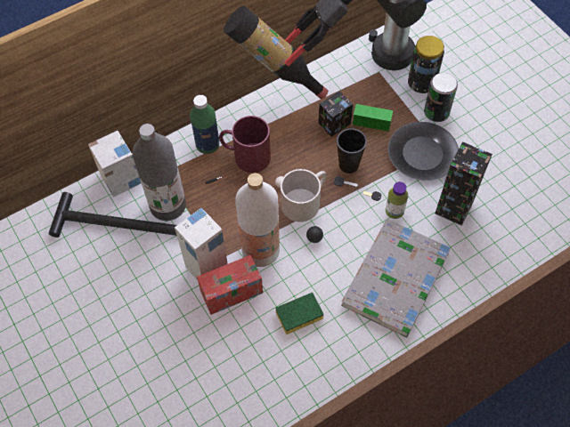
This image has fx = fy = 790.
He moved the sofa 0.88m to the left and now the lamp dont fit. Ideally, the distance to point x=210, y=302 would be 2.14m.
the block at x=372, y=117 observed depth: 1.96m
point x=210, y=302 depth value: 1.7m
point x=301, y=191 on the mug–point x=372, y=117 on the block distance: 0.26m
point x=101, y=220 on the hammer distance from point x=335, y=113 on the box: 0.61m
